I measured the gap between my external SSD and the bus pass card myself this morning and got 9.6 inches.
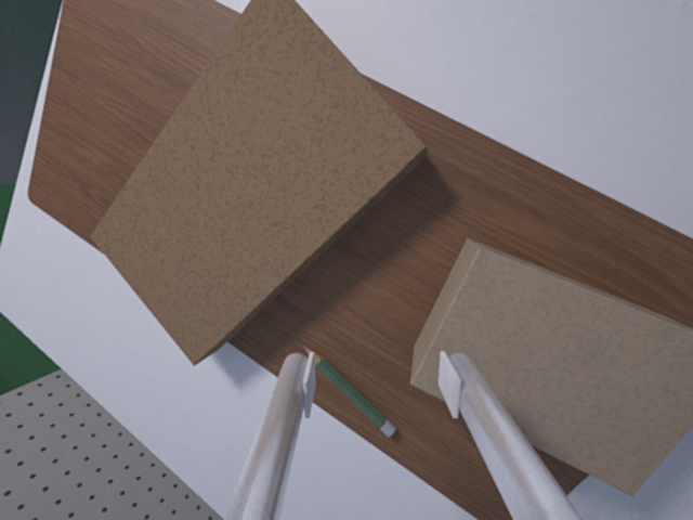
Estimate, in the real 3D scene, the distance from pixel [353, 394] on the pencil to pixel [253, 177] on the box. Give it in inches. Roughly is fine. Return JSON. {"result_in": 7}
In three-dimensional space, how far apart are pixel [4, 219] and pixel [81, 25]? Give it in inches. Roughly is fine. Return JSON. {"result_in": 81}
